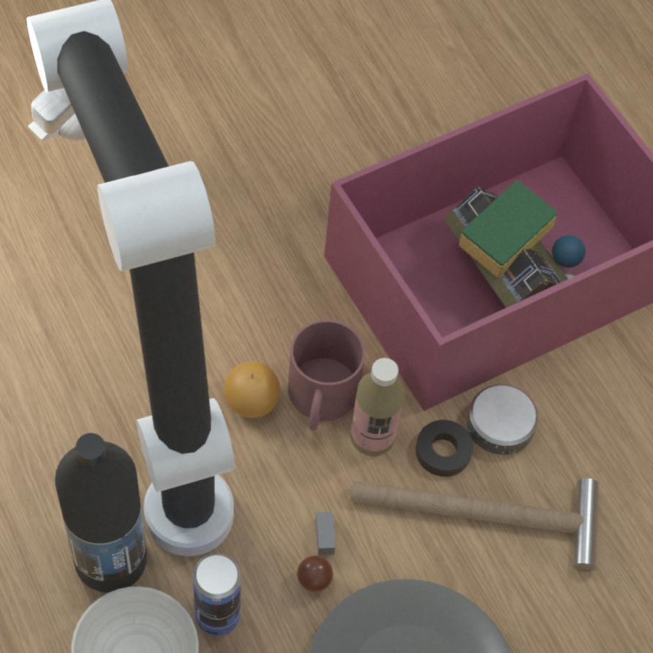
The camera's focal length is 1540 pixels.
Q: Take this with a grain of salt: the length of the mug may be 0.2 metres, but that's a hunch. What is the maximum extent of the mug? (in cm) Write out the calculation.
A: Distance ~ 190.9 cm
Edges: (322, 420), (329, 320)
Apparent size = sqrt((329 - 322)**2 + (420 - 320)**2) = 100 px
Actual size = distance * apparent size / focal length = 190.9 * 100 / 1540 = 12.4 cm
